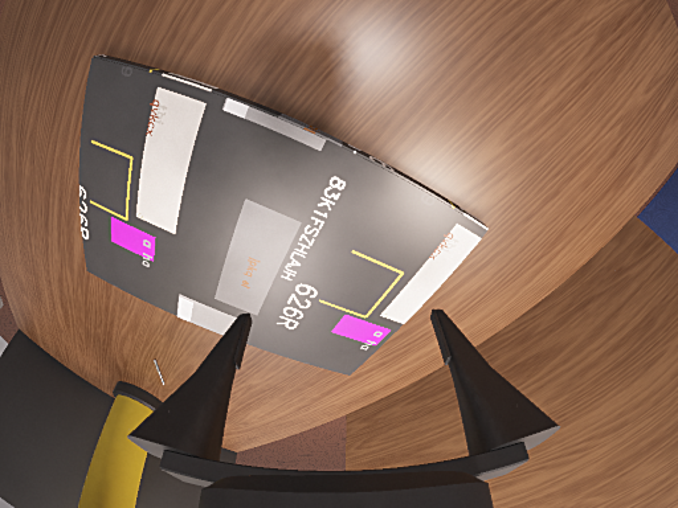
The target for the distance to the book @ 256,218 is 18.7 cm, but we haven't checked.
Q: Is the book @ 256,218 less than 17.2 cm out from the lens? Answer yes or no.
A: yes
